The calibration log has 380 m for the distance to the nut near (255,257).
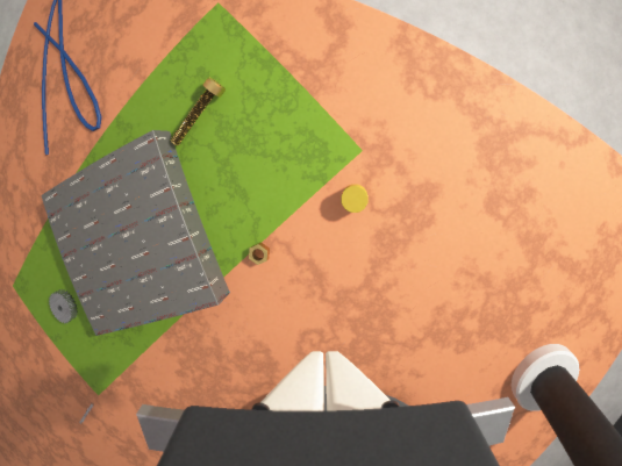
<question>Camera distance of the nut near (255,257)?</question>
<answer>I think there's been a mix-up: it looks like 378 millimetres, not 380 m.</answer>
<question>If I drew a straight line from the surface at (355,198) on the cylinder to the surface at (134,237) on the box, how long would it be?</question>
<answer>about 232 millimetres</answer>
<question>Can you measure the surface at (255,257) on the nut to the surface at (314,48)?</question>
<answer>about 221 millimetres</answer>
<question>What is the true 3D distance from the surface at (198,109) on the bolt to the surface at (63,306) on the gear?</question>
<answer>about 333 millimetres</answer>
